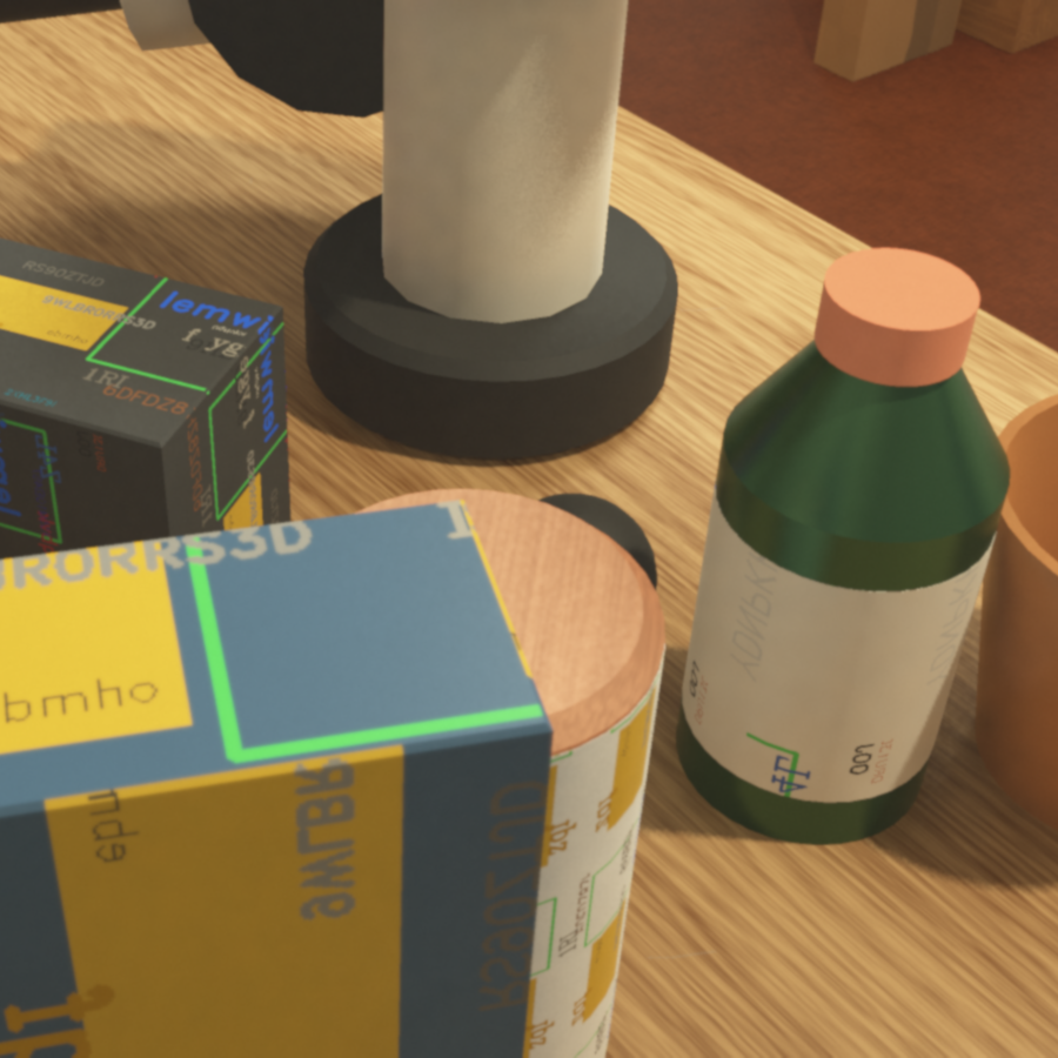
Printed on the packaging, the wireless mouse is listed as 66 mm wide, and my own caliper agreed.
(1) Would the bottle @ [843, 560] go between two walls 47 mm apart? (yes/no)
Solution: no
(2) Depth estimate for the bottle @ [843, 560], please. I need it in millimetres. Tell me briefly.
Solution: In camera coordinates, the bottle @ [843, 560] has a depth of 358 mm.
